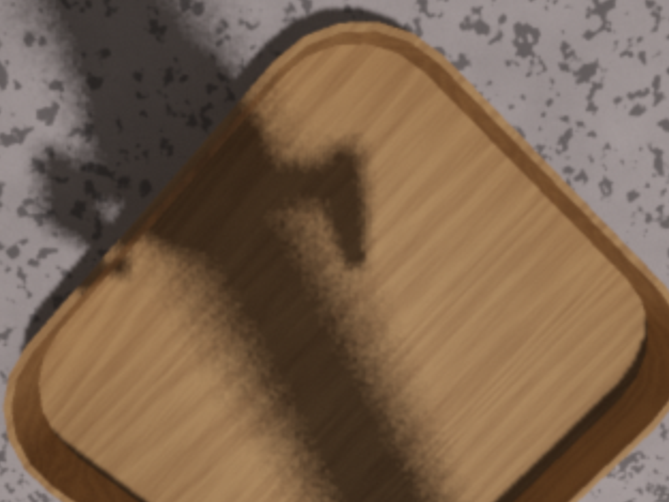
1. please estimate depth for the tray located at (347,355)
22.9 centimeters.
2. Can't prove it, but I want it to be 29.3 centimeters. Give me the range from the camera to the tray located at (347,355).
22.9 centimeters.
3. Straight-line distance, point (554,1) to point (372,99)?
7.2 centimeters.
